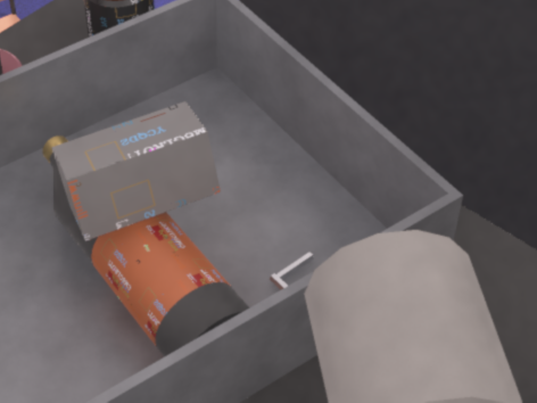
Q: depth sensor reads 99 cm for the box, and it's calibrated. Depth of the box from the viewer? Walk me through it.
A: Depth = 99.0 cm, as given
There's nothing to calculate: the depth is 99.0 cm.
